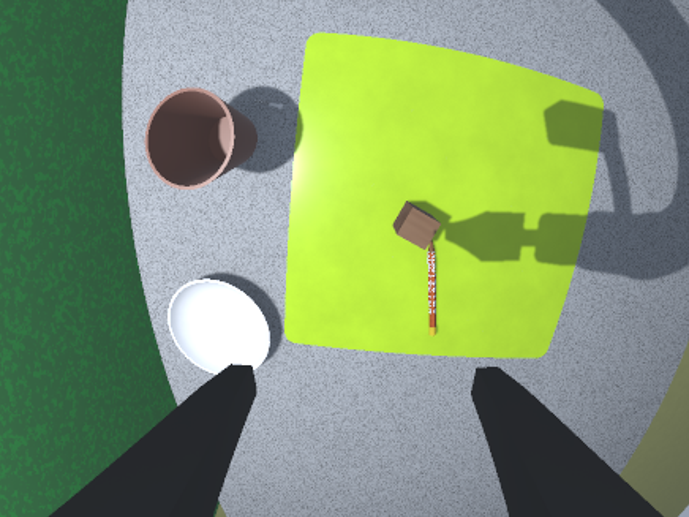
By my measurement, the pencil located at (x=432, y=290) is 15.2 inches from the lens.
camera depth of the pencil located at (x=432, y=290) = 15.2 inches
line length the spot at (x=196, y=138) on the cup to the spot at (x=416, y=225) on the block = 9.4 inches
